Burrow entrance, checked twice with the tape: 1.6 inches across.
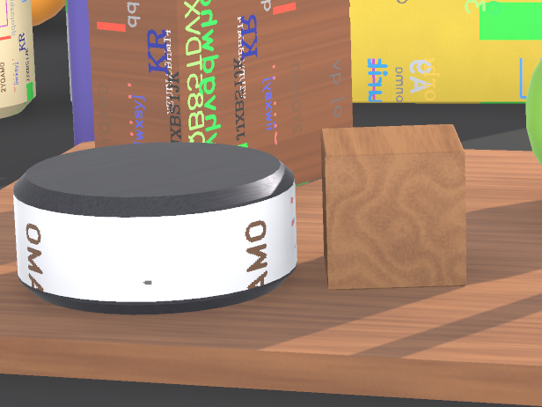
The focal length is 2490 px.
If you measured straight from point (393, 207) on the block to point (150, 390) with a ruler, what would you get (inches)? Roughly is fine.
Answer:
About 4 inches, straight-line.
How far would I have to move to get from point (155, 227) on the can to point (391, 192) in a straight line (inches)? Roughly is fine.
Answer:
Around 3 inches.
